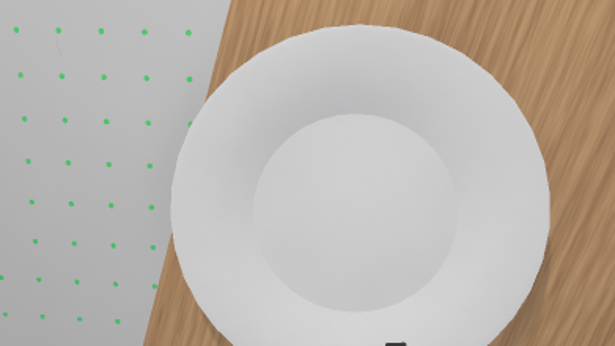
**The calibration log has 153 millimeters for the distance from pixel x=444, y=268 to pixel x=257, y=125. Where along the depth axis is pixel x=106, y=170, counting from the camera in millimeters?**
302

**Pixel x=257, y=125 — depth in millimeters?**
276

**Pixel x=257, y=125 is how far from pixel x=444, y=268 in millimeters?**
153

